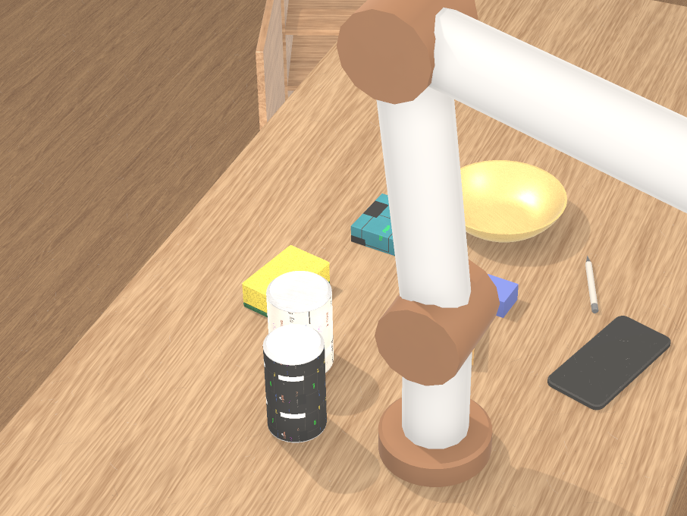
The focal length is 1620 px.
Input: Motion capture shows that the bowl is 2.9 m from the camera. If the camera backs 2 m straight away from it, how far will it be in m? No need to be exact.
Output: 4.9
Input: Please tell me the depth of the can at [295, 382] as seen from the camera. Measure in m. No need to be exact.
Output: 2.3
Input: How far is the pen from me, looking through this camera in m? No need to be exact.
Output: 2.7
